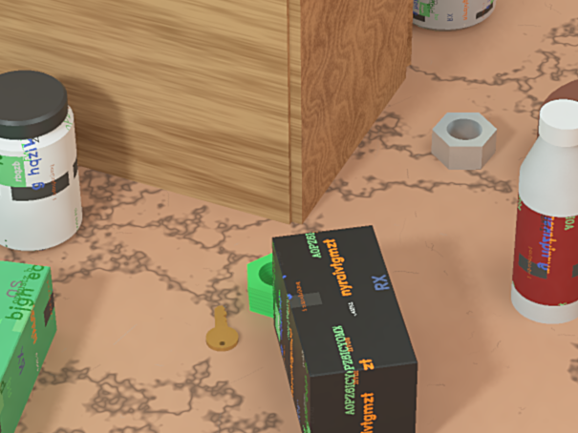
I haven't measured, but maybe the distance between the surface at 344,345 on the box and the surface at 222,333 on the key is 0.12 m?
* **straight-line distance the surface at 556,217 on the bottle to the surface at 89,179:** 0.35 m
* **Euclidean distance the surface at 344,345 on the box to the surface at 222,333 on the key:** 0.13 m
